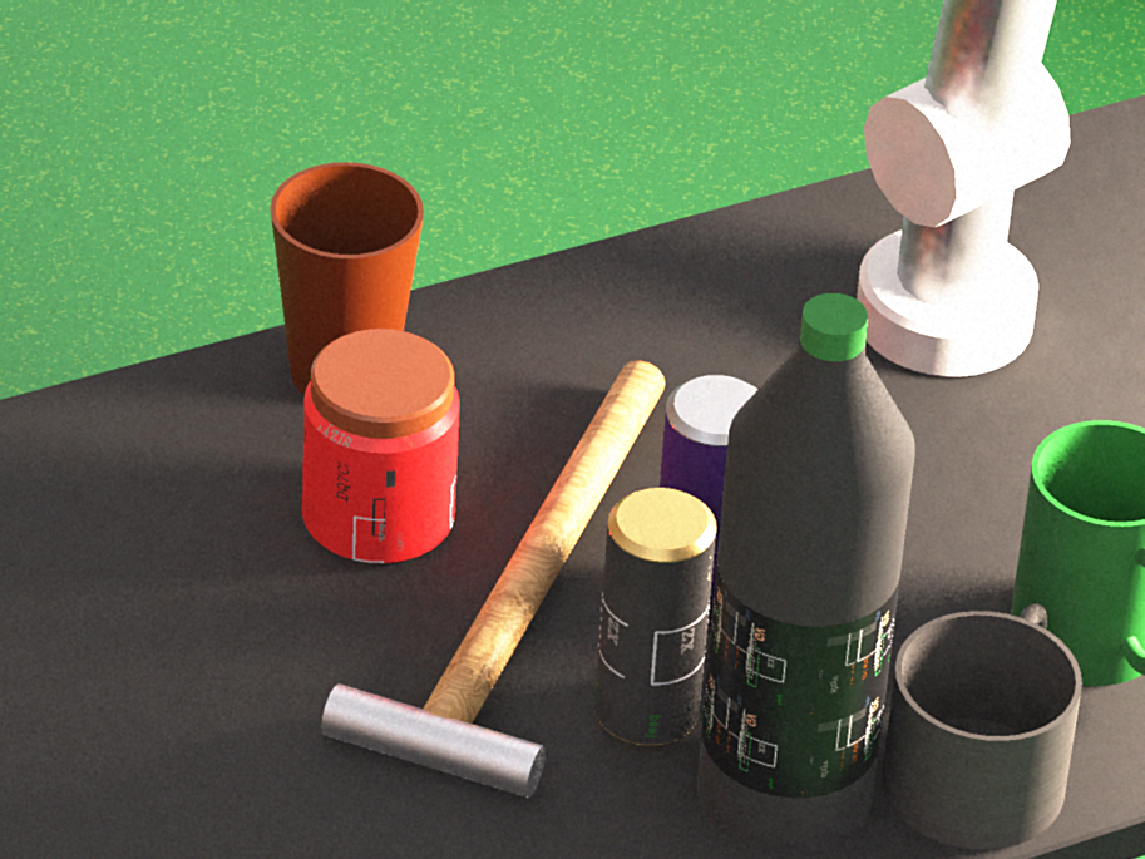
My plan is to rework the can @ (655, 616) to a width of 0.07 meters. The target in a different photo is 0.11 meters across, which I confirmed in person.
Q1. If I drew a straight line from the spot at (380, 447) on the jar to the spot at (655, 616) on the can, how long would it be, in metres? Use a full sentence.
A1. Going straight from the spot at (380, 447) on the jar to the spot at (655, 616) on the can covers 0.19 meters.

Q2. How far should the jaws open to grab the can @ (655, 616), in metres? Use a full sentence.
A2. Edge to edge, the can @ (655, 616) spans 0.05 meters.

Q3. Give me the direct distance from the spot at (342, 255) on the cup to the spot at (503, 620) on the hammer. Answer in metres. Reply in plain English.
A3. Straight-line distance, the spot at (342, 255) on the cup to the spot at (503, 620) on the hammer: 0.22 meters.

